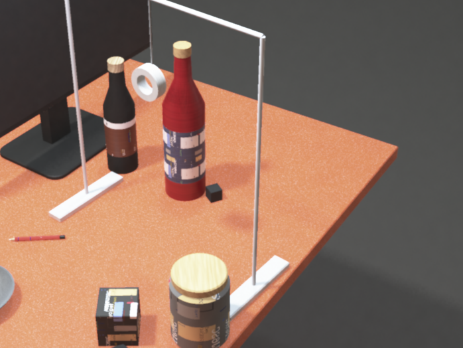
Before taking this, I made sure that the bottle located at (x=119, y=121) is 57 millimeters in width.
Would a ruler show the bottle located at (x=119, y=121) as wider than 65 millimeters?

no

